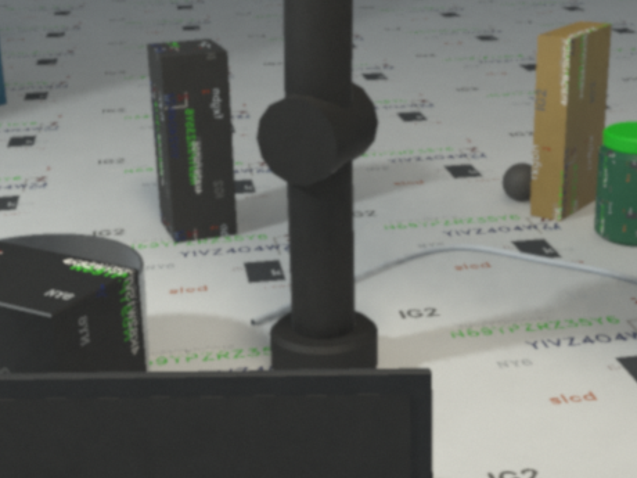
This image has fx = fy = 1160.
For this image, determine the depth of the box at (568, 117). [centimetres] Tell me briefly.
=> It's 117.3 cm away.
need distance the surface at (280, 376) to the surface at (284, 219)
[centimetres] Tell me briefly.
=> Close to 77.8 cm.
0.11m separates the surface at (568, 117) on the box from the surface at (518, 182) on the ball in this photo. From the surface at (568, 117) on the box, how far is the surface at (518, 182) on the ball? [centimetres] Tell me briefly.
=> No need to estimate: it's 11 cm.
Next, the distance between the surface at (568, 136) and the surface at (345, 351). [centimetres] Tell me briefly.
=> It comes to 46.5 cm.
